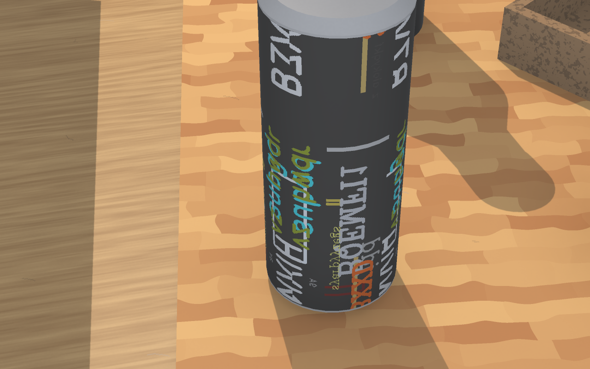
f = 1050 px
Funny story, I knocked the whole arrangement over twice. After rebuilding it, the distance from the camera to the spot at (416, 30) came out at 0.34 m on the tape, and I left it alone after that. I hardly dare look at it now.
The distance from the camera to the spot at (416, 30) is 0.34 m.
